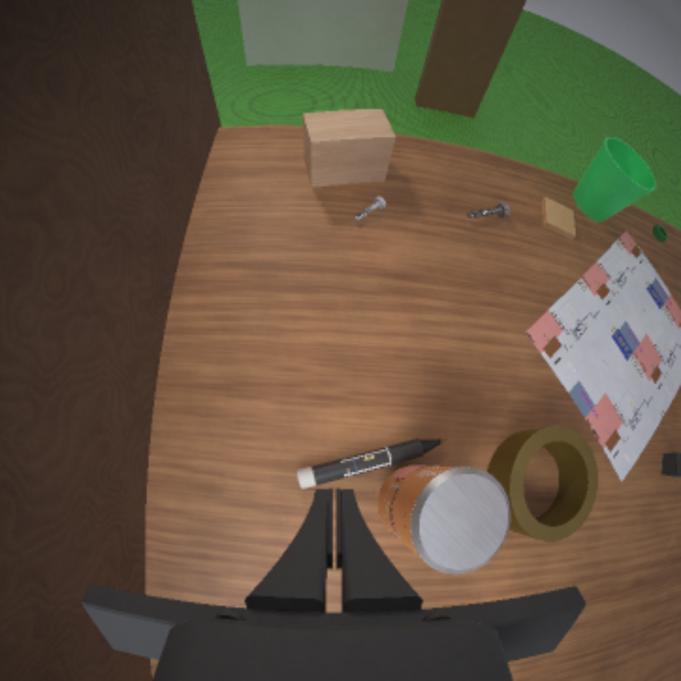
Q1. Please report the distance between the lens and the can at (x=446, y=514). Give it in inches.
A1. ~7.5 in.

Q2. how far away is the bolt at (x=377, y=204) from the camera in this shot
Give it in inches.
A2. ~15.3 in.

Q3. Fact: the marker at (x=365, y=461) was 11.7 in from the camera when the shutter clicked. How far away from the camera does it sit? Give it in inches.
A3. 11.7 in.

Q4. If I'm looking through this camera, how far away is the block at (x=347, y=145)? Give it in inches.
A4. ~13.7 in.

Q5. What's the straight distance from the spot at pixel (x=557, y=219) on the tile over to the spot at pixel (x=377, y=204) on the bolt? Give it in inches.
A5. ~9.3 in.

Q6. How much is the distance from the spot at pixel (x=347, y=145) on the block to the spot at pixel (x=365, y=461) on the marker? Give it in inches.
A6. ~11.9 in.

